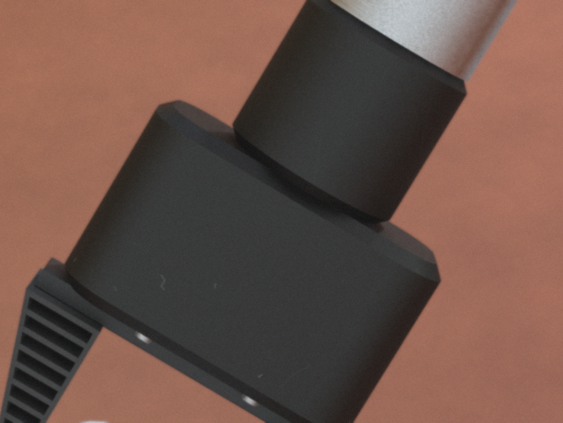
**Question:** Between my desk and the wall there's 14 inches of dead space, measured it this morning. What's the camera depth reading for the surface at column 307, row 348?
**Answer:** 24 inches

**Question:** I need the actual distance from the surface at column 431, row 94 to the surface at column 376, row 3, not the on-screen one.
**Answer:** 1 inch

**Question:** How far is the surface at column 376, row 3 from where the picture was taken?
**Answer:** 23 inches

